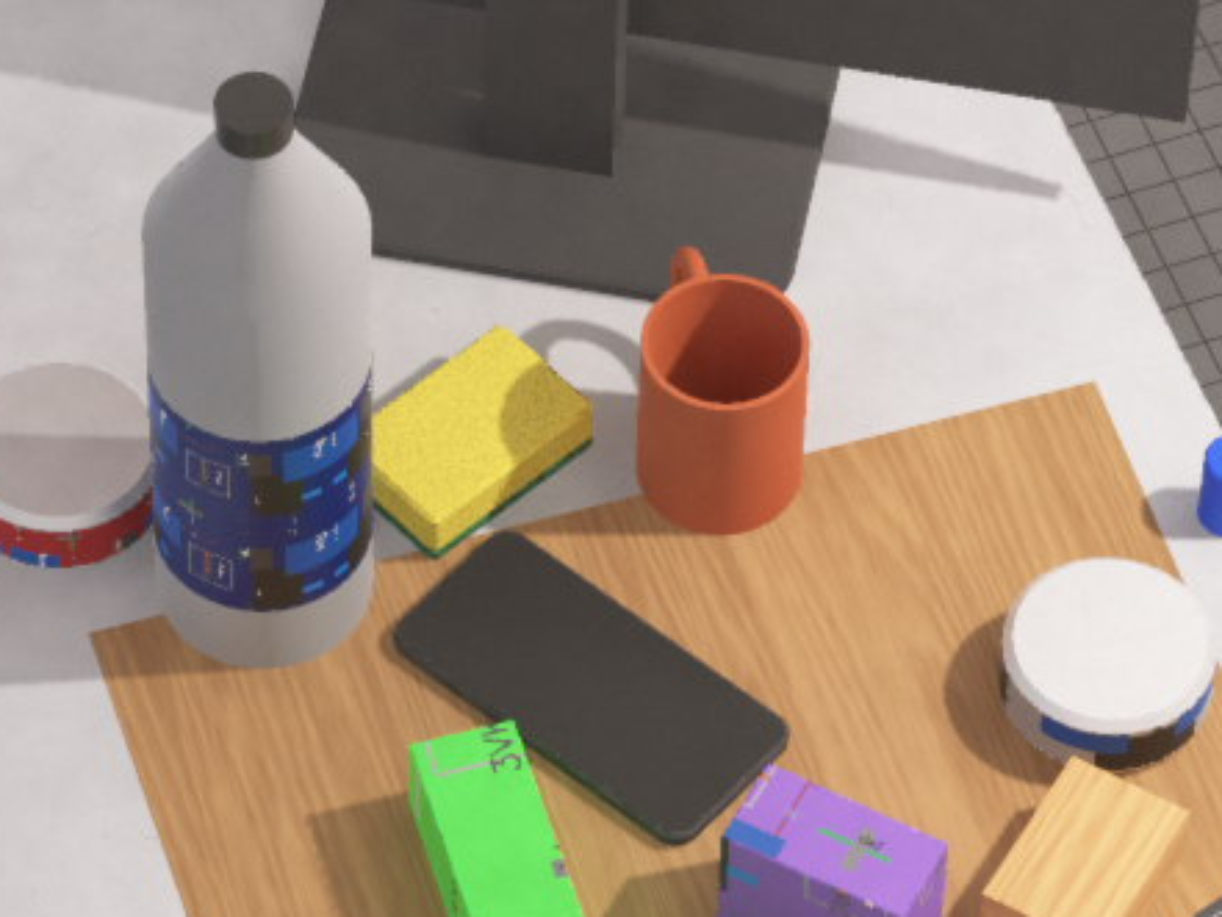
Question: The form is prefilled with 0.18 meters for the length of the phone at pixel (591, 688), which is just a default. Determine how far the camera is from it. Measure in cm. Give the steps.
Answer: Physical size ~ 15.4 cm
Edges: (444, 582), (742, 795)
Size in the image = sqrt((742 - 444)**2 + (795 - 582)**2) = 366 px
Focal length ~ 8620 px
Depth = focal length * physical size / size in the image = 8620 * 15.4 / 366 = 362.7 cm
